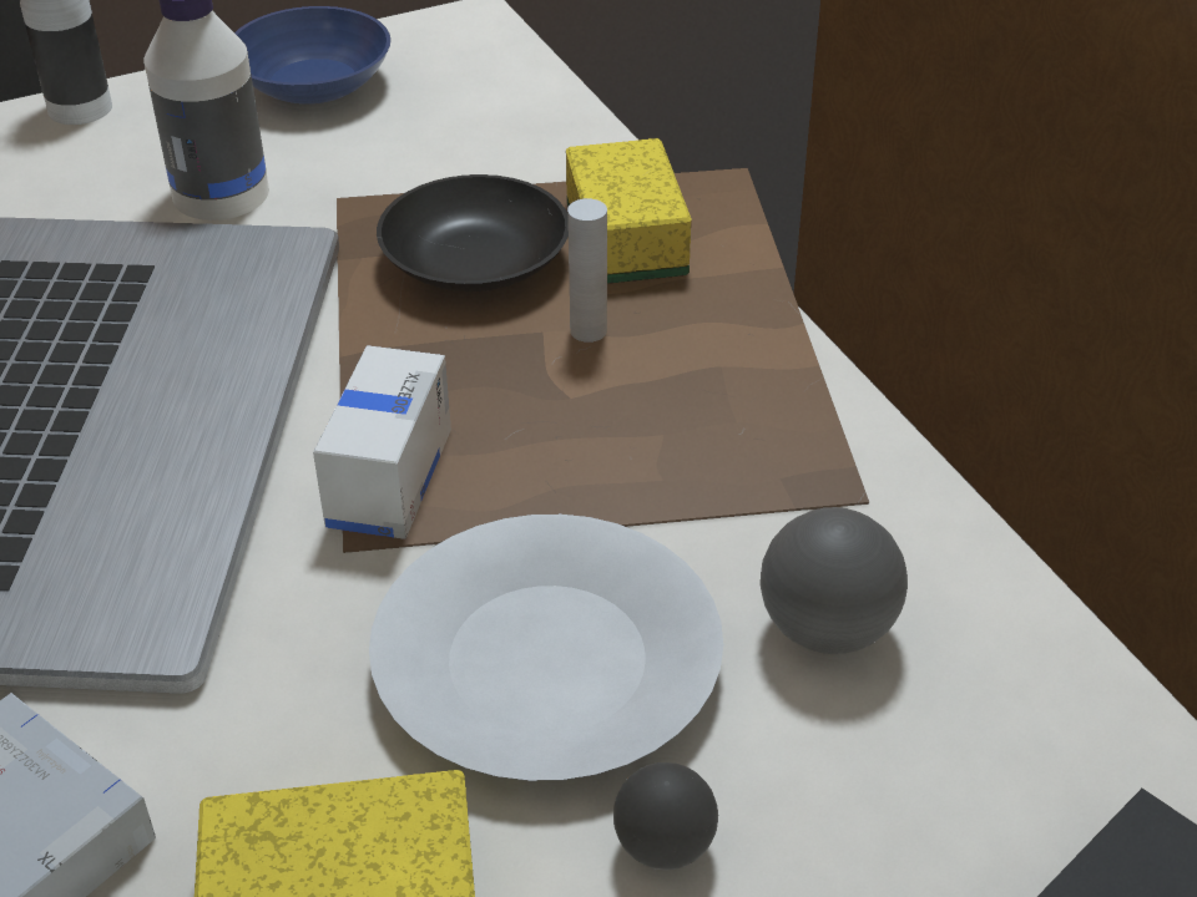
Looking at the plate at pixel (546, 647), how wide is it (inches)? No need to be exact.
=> ~6 inches.
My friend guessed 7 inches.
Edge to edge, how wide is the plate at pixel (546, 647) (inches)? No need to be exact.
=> ~6 inches.
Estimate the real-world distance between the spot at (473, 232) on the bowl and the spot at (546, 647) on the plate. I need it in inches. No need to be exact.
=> ~13 inches.
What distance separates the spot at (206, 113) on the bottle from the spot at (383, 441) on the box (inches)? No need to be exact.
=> ~12 inches.
